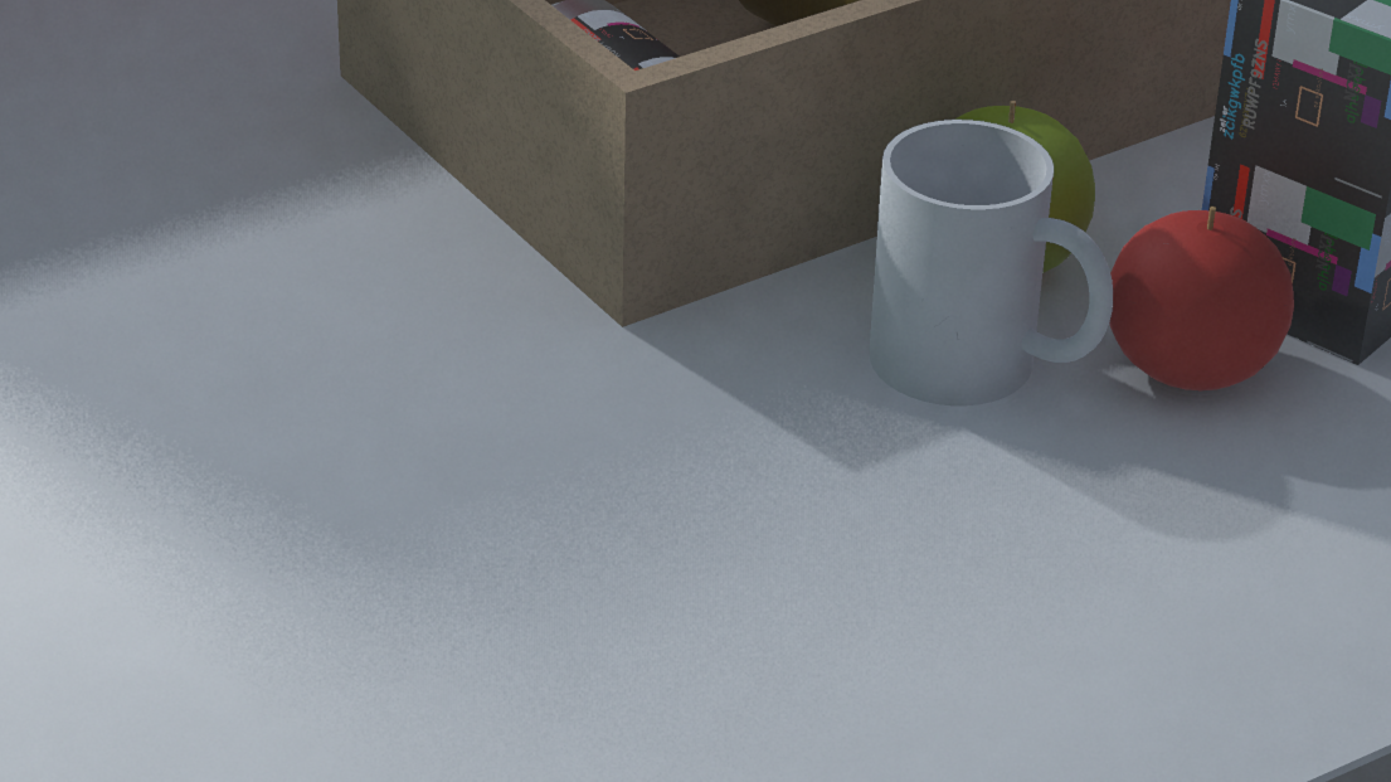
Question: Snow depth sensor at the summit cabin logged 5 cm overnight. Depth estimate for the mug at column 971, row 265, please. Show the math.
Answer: Real span ≈ 9.8 cm
Endpoints: (877, 257), (1109, 273)
Span in pixels = sqrt((1109 - 877)^2 + (273 - 257)^2) = 233 px
Focal length ≈ 3100 px
Depth = focal length * real span / span in pixels = 3100 * 9.8 / 233 = 130.4 cm
